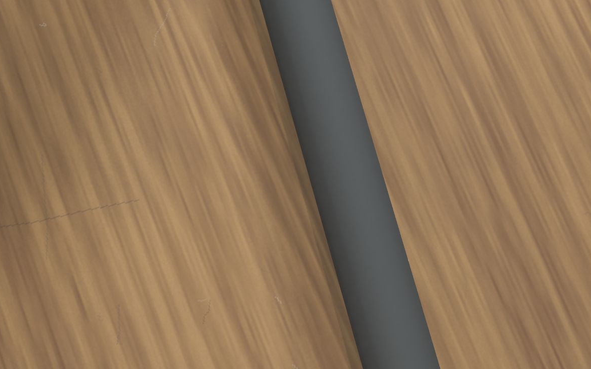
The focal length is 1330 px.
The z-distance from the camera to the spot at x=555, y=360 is 460 millimeters.
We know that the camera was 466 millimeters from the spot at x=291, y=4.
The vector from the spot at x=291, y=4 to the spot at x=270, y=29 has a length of 13 millimeters.
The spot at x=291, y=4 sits 466 millimeters from the camera.
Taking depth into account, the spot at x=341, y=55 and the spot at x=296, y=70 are 17 millimeters apart.
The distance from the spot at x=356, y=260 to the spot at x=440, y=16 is 106 millimeters.
